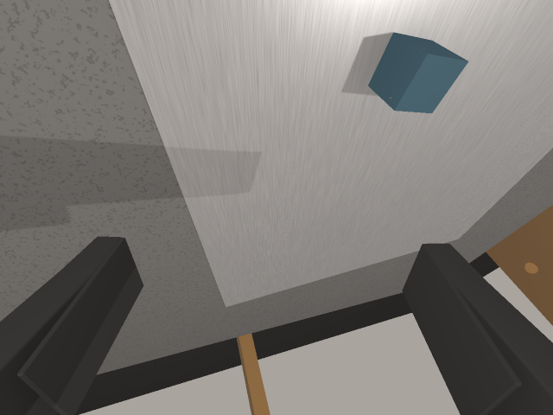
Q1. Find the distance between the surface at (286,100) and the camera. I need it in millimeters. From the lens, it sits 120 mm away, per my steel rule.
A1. The answer is 120 mm.

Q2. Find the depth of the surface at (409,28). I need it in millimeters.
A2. The camera is 112 mm from the surface at (409,28).

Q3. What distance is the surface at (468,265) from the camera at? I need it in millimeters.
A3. 87 mm from the camera.

